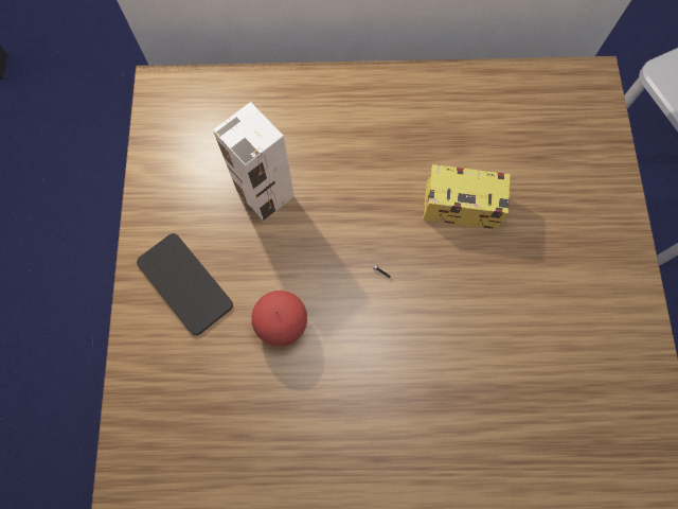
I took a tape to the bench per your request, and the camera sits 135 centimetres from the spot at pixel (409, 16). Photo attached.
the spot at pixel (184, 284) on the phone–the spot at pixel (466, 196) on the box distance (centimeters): 59
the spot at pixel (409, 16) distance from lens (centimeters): 135
